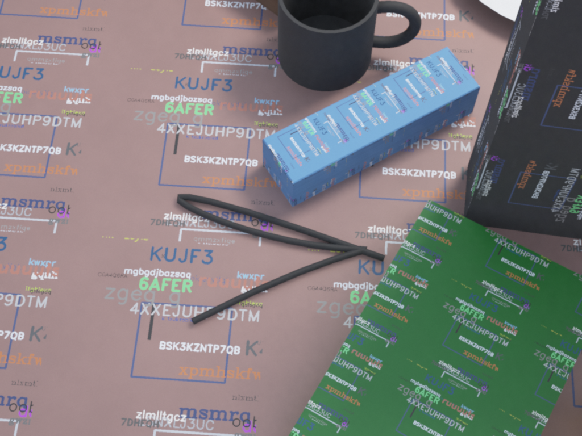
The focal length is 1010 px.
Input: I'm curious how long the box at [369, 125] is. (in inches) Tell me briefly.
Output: close to 6.9 in
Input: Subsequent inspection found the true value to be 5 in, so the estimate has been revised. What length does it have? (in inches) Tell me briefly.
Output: 5 in, as you mentioned.
